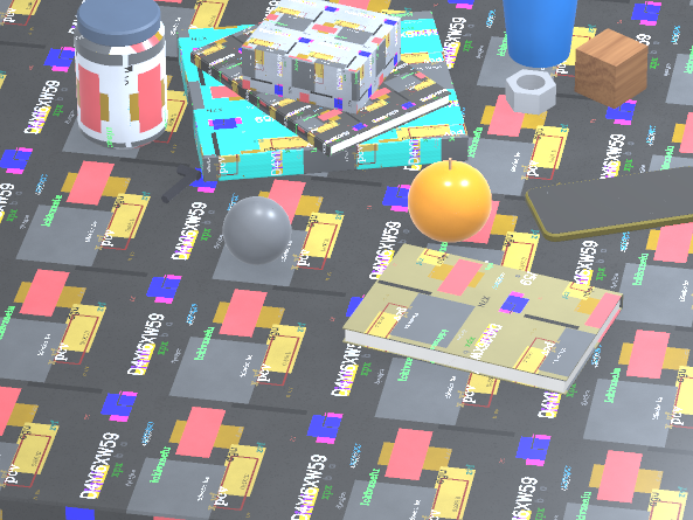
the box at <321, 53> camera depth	4.08m
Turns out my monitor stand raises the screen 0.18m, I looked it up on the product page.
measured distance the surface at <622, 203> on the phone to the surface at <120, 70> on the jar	0.44m
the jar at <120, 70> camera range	4.05m
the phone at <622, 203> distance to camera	4.01m
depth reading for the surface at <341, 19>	4.12m
